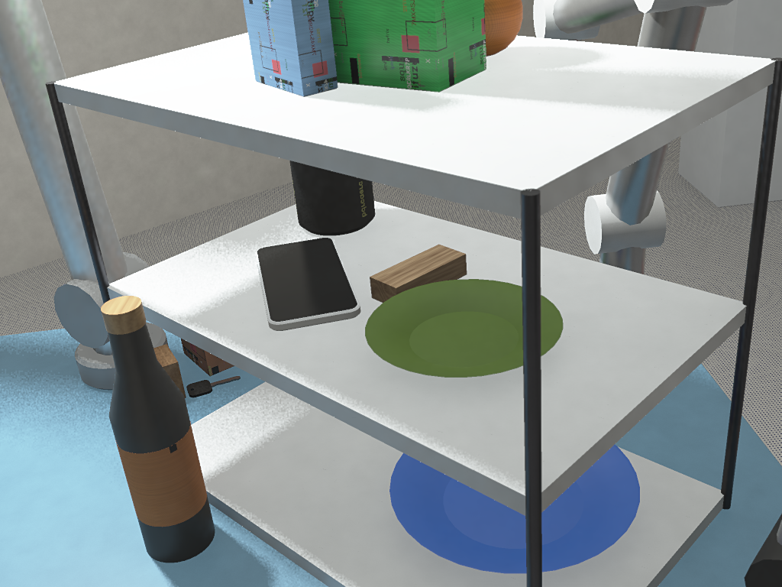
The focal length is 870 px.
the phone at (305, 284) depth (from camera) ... 72 cm
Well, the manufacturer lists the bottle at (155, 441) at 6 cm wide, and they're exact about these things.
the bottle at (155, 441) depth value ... 71 cm
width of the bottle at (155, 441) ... 6 cm
